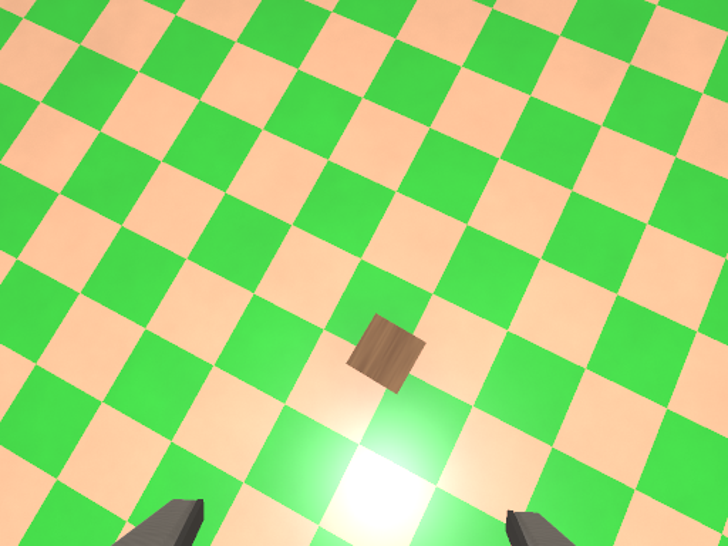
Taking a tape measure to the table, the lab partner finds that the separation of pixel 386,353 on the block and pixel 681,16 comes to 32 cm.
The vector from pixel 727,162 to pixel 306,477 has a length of 34 cm.
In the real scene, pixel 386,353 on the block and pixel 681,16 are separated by 32 cm, point to point.
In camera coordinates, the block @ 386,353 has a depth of 30 cm.
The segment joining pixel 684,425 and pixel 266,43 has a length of 37 cm.
